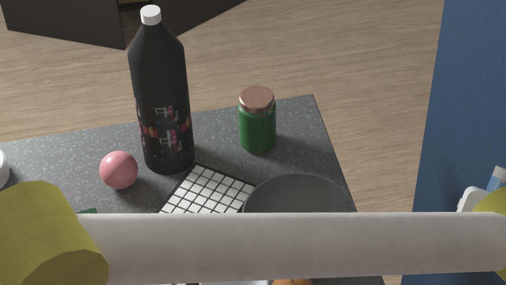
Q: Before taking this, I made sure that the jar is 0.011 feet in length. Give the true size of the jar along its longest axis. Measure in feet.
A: That 0.011 feet doesn't fit this picture. I'd estimate 0.4 feet.
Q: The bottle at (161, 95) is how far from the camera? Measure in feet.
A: Roughly 4.5 feet.
